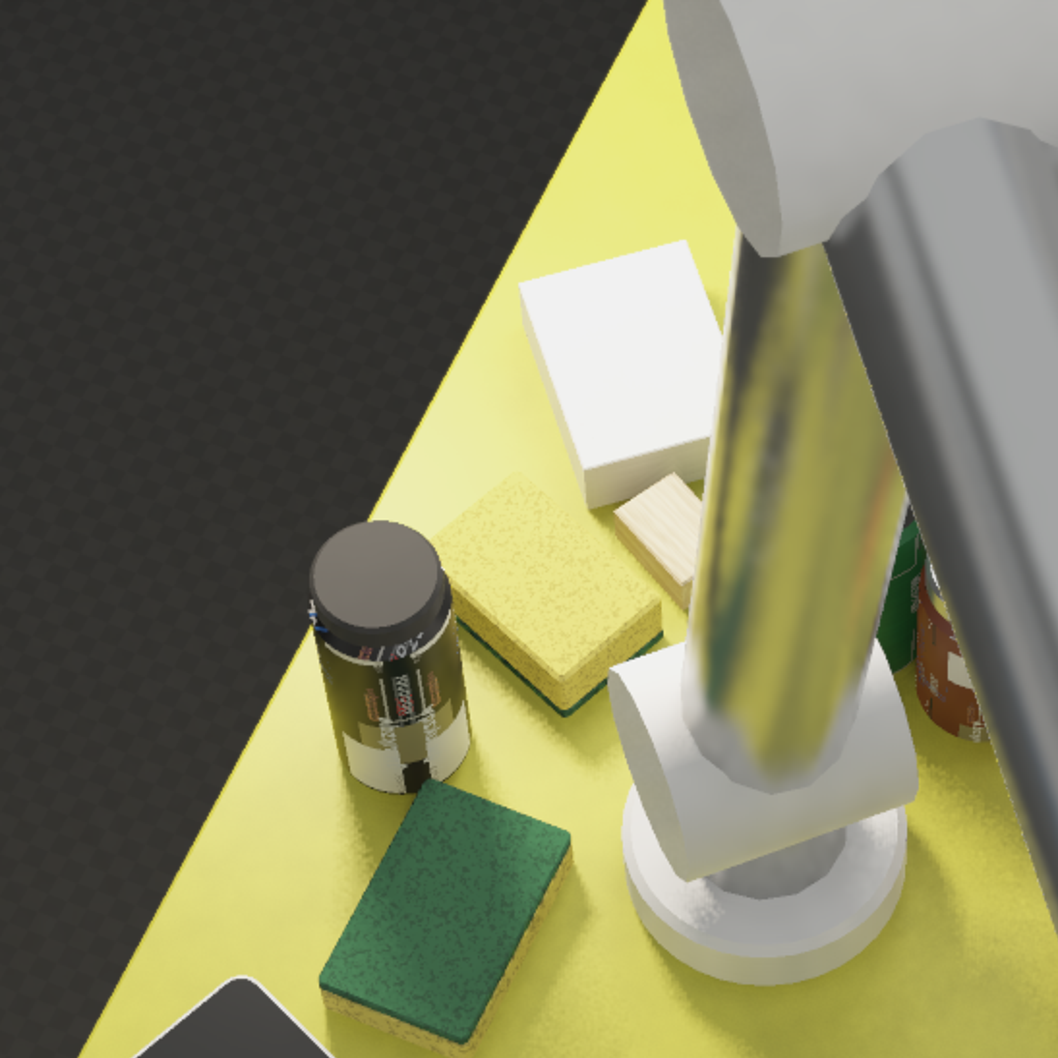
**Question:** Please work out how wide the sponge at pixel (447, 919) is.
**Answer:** ~0.08 m

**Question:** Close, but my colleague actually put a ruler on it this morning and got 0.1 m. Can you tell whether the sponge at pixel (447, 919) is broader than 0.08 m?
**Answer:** Yes

